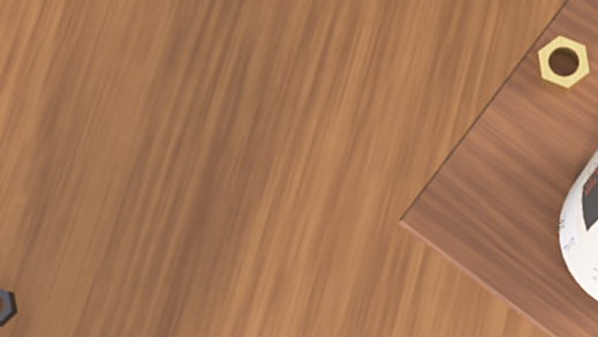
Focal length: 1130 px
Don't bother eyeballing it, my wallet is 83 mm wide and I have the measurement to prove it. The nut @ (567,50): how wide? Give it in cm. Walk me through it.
Depth ≈ 38.2 cm
Edges: (538, 55), (586, 74)
Size in the image = √((586 − 538)² + (74 − 55)²) = 52 px
Actual size = depth × size in the image / focal length = 38.2 × 52 / 1130 = 1.8 cm
